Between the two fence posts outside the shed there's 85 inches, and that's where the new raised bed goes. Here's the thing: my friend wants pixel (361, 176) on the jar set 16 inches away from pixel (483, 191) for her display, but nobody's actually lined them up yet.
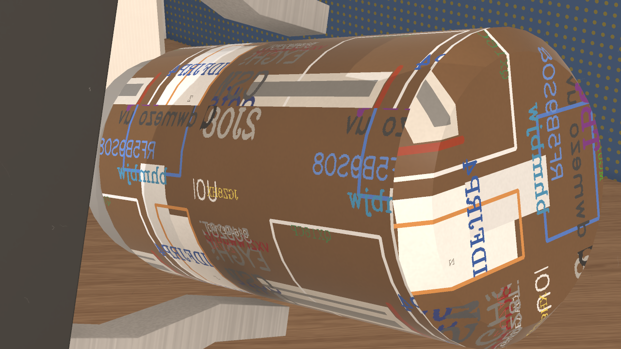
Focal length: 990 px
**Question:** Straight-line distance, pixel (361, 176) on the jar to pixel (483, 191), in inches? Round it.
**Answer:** 1 inch

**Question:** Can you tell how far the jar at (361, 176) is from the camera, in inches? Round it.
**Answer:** 9 inches

